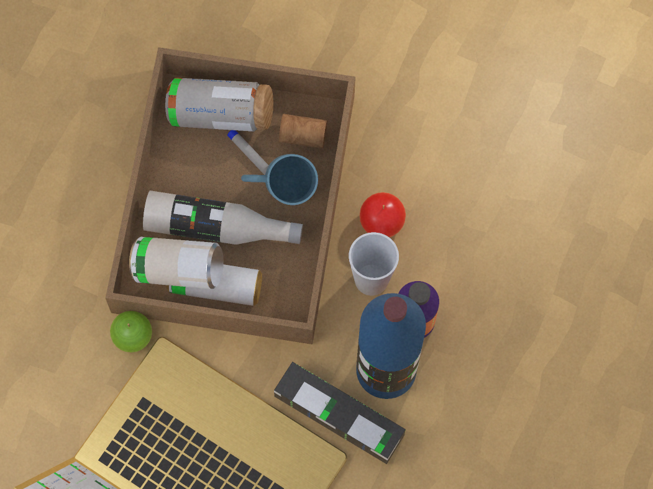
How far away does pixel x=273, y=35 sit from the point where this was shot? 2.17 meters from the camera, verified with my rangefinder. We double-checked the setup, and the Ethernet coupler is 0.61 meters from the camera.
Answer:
The camera is 2.17 meters from pixel x=273, y=35.
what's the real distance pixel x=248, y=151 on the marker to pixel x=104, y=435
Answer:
Straight line: 0.38 meters.
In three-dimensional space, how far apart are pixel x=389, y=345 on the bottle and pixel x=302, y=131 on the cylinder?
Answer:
It comes to 0.36 meters.
